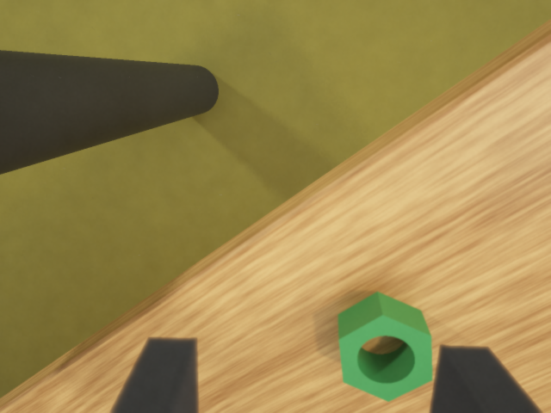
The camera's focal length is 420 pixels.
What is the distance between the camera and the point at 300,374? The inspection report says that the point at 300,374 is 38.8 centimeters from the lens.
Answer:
38.8 centimeters from the camera.
